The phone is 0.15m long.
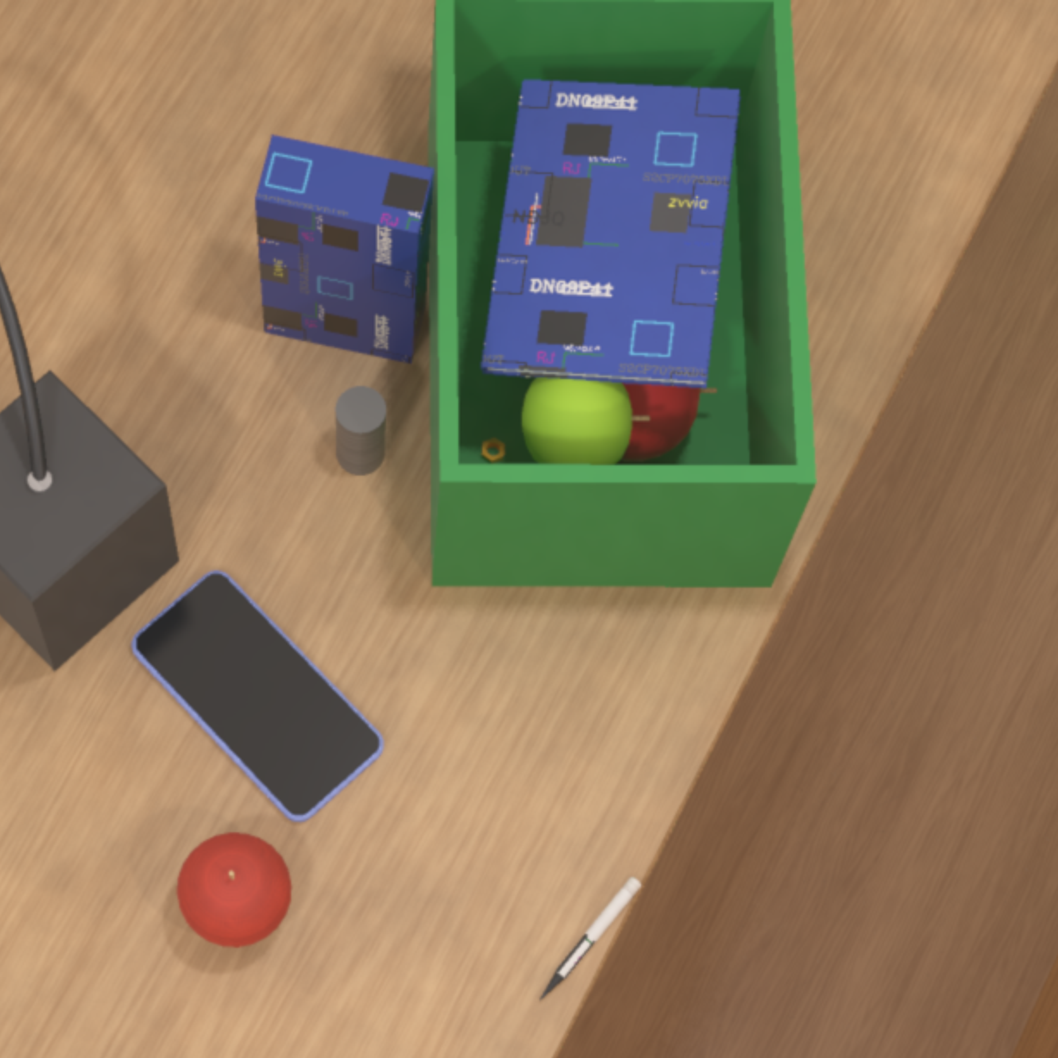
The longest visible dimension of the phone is 0.15m.
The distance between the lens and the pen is 1.61m.
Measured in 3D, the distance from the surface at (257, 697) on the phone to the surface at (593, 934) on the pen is 0.24m.
